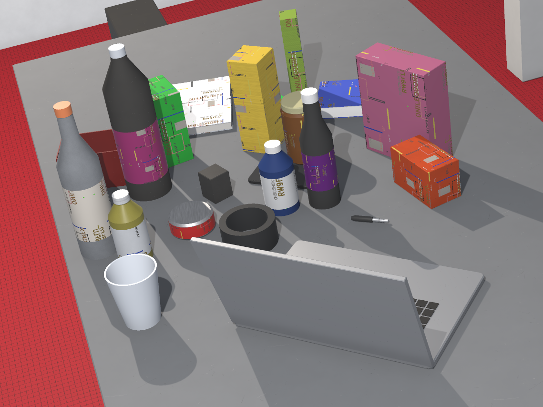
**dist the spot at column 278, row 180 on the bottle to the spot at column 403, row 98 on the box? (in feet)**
0.9 ft

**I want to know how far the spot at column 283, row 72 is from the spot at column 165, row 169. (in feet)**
1.7 ft

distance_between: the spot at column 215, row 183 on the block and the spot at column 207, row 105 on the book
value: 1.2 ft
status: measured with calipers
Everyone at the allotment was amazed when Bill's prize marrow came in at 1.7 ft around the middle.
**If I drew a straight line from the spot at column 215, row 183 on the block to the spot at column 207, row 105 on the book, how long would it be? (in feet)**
1.2 ft

